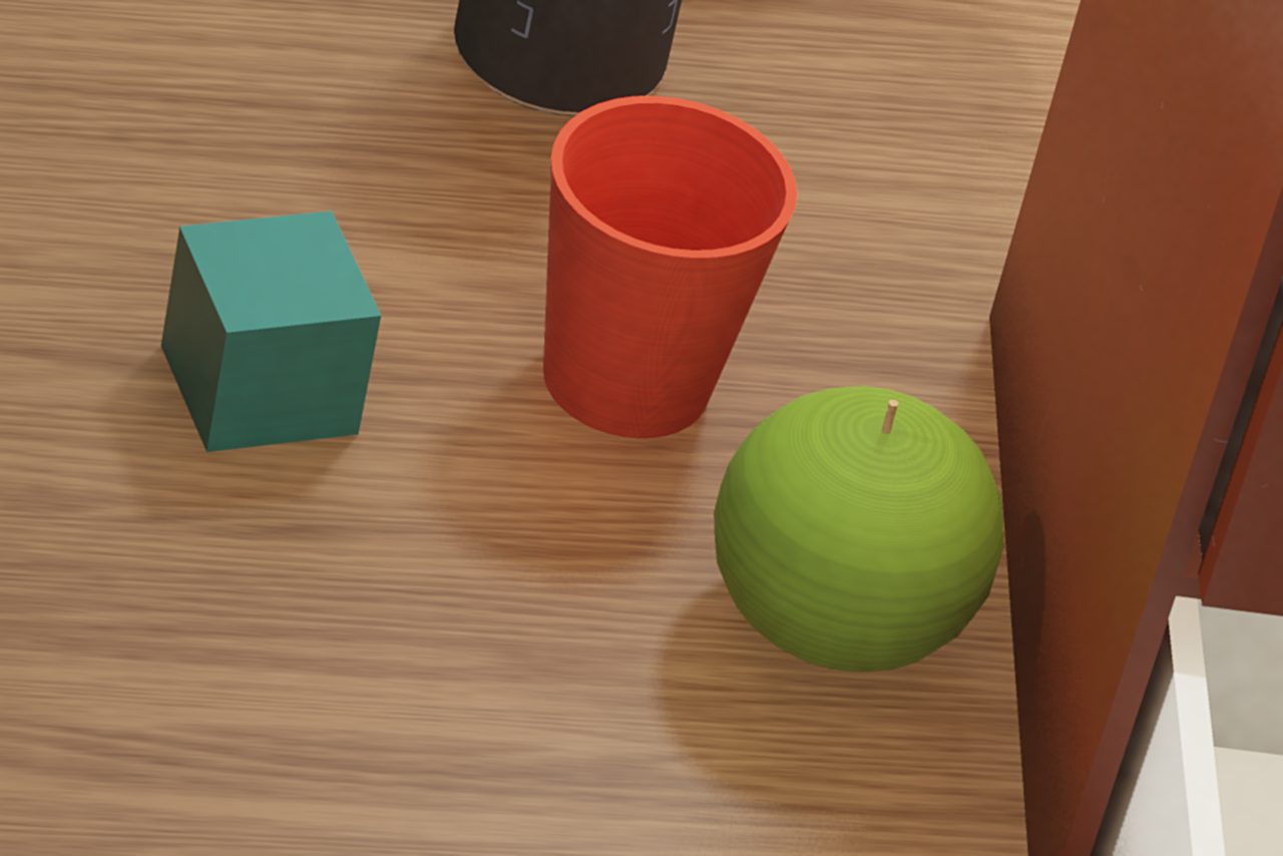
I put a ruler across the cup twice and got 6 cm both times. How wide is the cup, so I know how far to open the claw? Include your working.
True size ≈ 6.0 cm (as stated)
Answer: 6.0 cm
